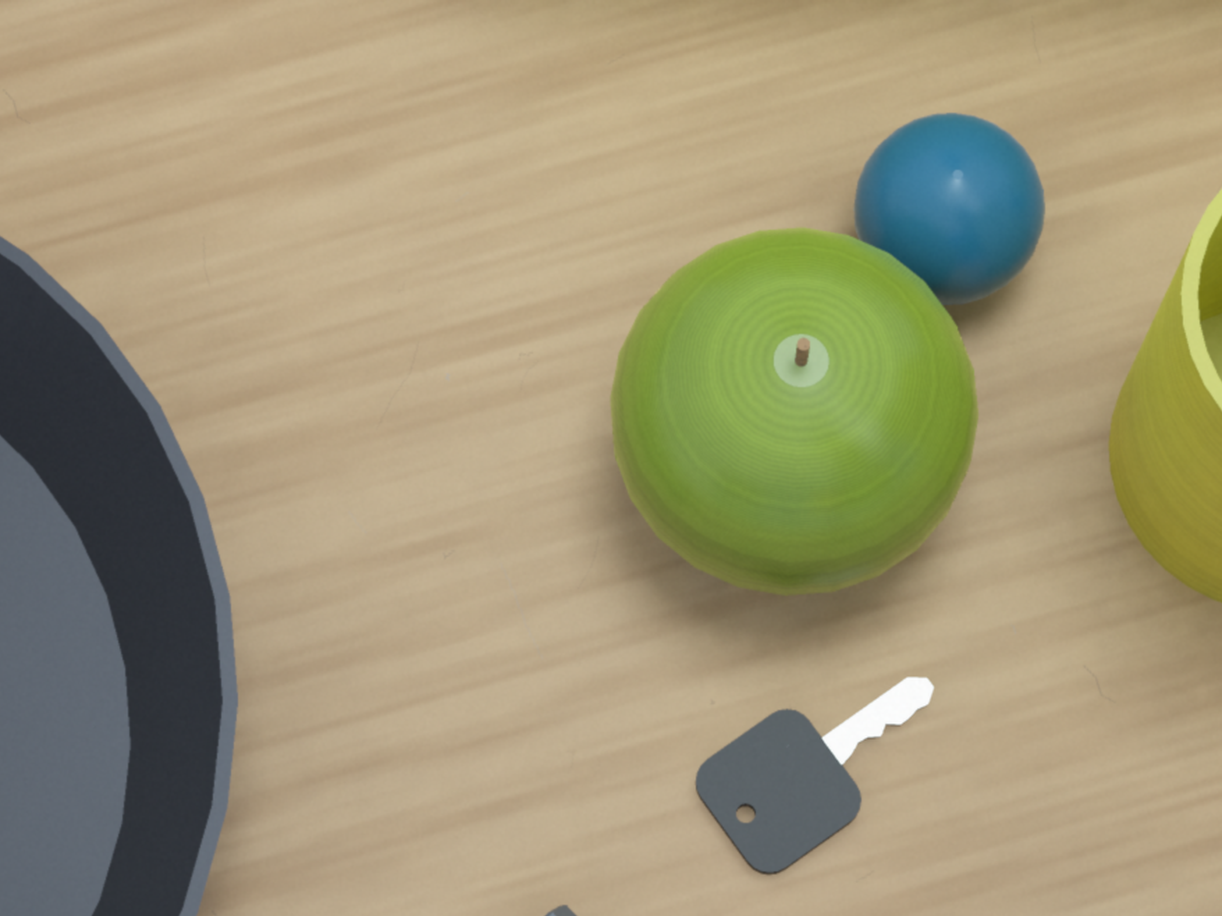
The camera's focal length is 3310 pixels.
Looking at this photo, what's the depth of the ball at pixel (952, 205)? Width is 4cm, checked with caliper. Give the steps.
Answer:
Actual size = 4.0 cm, as given
Edges: (880, 144), (1027, 259)
Size in pixels = √((1027 - 880)² + (259 - 144)²) = 187 px
Depth = focal length · actual size / size in pixels = 3310 · 4.0 / 187 = 70.8 cm
